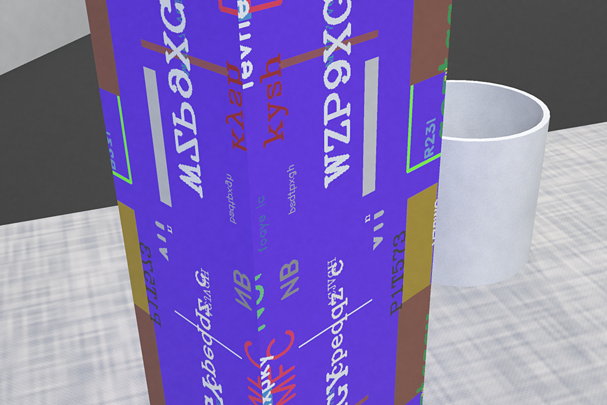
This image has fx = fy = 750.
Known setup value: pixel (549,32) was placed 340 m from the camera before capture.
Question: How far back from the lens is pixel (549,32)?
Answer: About 337 cm, going by the photo. Is 340 m a typo?

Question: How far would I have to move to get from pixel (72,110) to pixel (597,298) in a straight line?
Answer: 250 cm.

